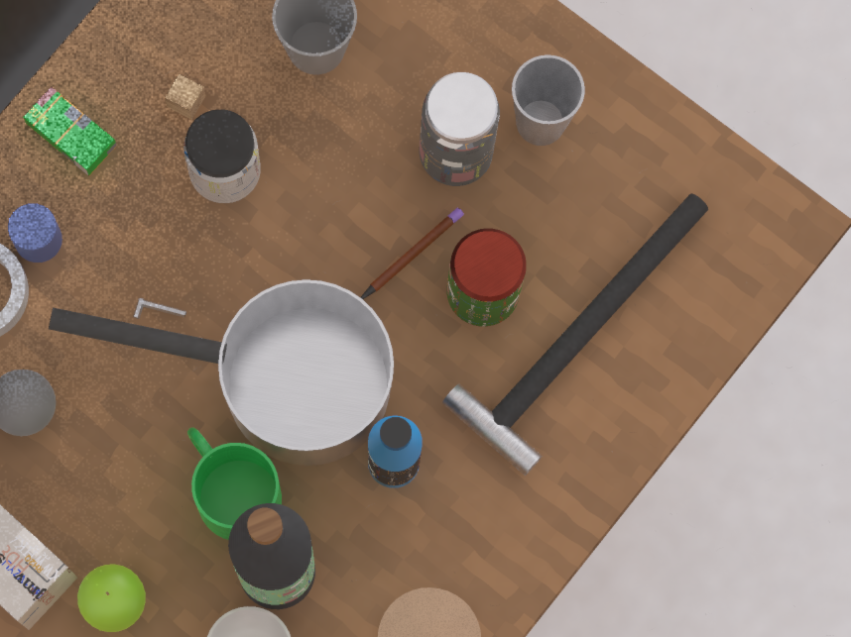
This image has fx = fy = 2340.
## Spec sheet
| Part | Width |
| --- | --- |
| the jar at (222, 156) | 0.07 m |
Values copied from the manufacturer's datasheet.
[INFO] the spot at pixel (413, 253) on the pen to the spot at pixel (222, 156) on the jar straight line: 0.22 m
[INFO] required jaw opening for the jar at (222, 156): 0.07 m
